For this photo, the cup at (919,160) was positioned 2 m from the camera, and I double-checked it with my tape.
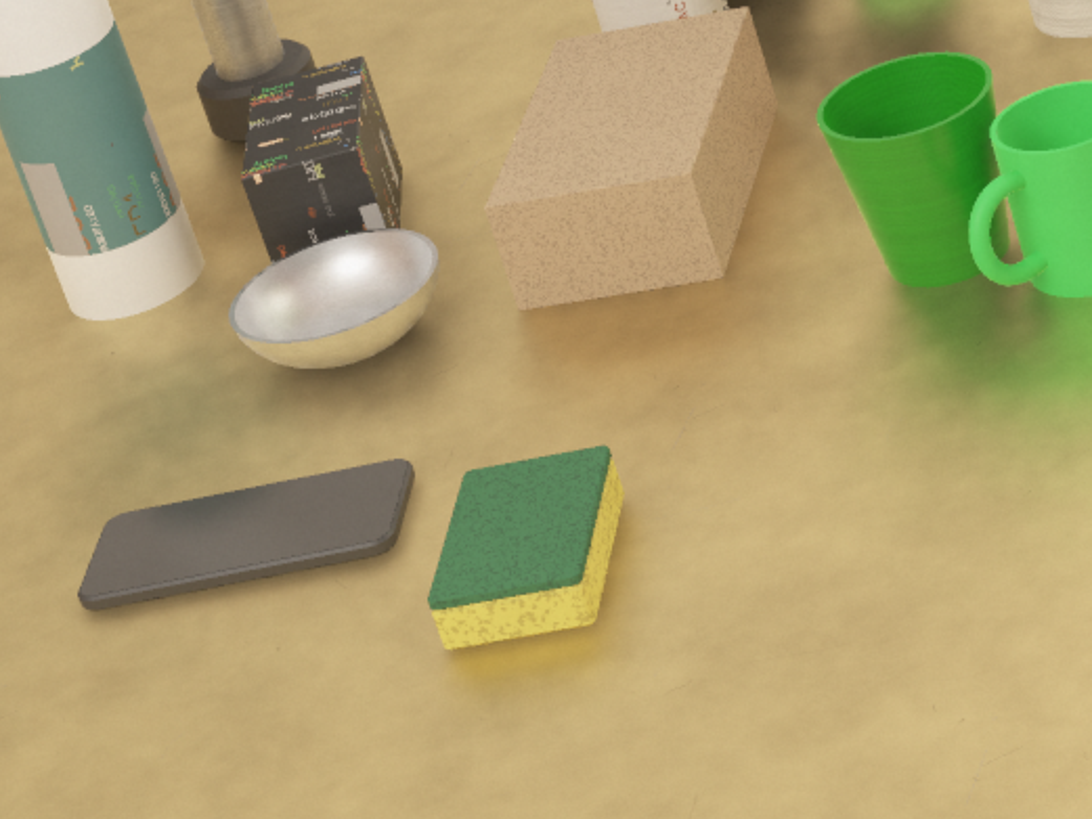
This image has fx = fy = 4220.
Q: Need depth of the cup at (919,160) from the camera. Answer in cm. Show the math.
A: Distance from the camera = 200.0 cm (from the question)
Answer: 200.0 cm
